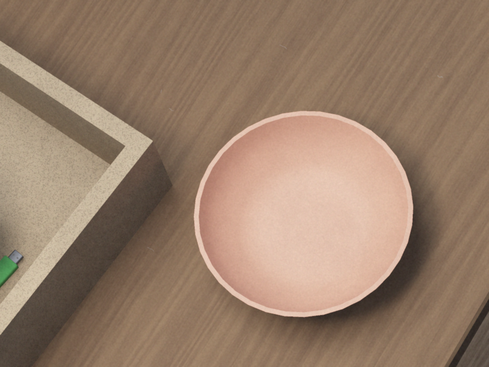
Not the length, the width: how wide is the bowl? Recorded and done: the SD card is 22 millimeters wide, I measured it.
137 millimeters
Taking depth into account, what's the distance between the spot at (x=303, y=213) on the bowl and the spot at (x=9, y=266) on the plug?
194 millimeters
